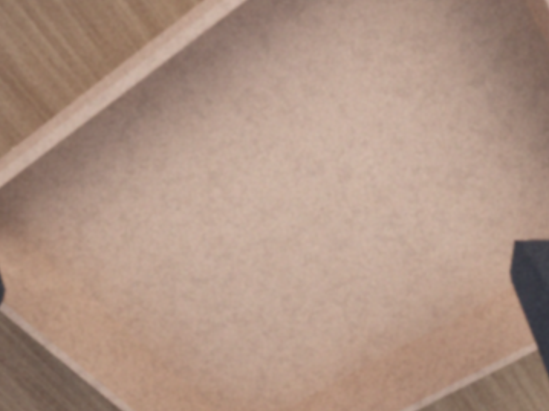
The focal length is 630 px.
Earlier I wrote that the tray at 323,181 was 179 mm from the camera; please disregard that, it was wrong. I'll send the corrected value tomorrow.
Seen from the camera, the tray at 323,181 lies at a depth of 145 mm.
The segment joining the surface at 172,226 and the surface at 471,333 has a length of 78 mm.
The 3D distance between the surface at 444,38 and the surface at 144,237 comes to 83 mm.
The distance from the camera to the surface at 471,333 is 156 mm.
